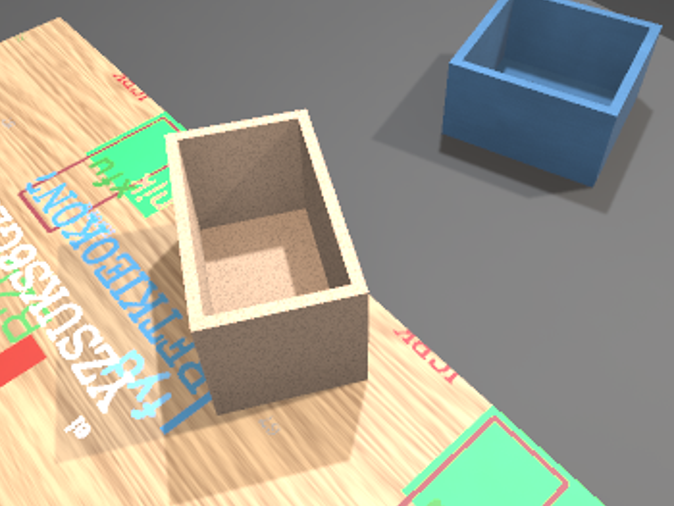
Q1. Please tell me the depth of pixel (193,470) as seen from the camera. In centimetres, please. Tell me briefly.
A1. Roughly 37.2 centimeters from the viewpoint.

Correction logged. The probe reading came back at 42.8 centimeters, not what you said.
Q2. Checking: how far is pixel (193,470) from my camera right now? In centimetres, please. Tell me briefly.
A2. 42.8 centimeters.

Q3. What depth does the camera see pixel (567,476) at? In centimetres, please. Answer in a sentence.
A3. It's 42 centimeters away.

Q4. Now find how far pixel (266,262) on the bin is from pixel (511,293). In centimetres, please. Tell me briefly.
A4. 16.9 centimeters

